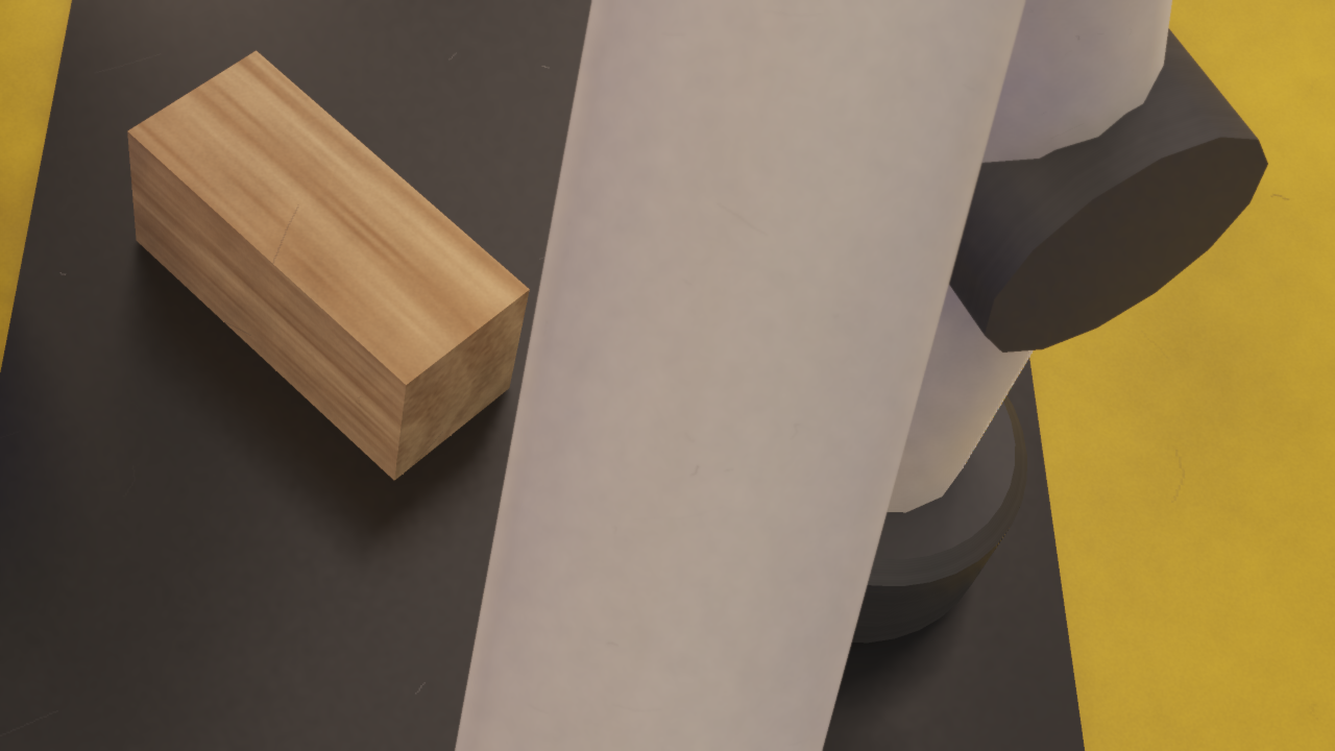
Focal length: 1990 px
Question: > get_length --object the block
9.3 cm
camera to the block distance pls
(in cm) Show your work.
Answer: Real size ≈ 9.3 cm (as stated)
Edges: (165, 108), (485, 407)
Apparent size = sqrt((485 - 165)^2 + (407 - 108)^2) = 438 px
Distance = focal length * real size / apparent size = 1990 * 9.3 / 438 = 42.3 cm
